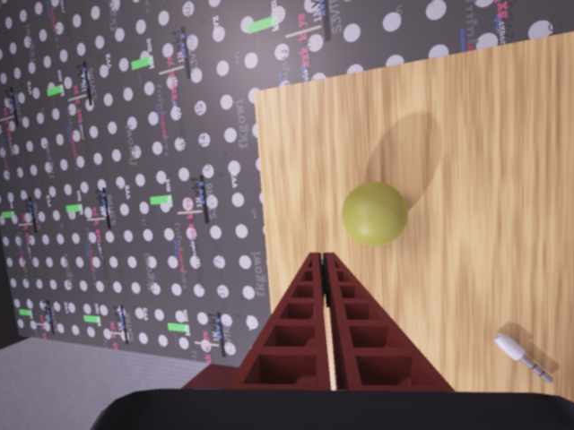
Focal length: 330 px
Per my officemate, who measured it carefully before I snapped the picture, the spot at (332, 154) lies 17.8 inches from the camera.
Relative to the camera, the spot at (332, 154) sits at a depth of 17.8 inches.
